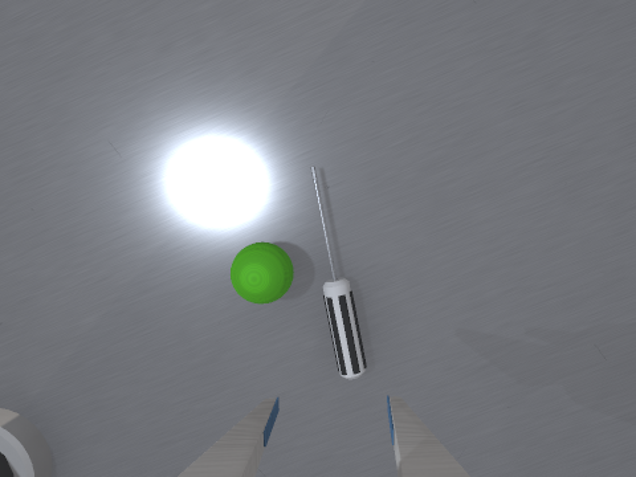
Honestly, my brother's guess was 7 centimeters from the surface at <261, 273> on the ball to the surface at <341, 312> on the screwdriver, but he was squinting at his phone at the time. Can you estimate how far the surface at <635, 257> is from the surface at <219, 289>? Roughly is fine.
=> 31 centimeters
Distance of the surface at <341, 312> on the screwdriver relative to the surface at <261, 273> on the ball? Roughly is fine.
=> 6 centimeters
